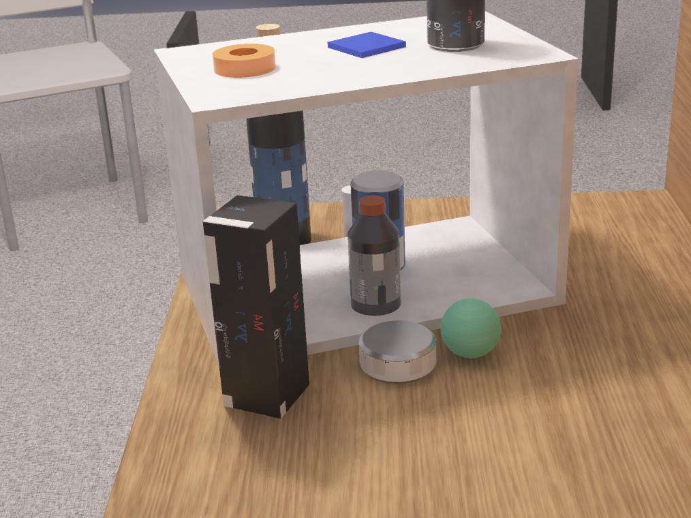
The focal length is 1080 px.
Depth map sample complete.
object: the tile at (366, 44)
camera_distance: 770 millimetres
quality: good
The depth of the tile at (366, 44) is 770 millimetres.
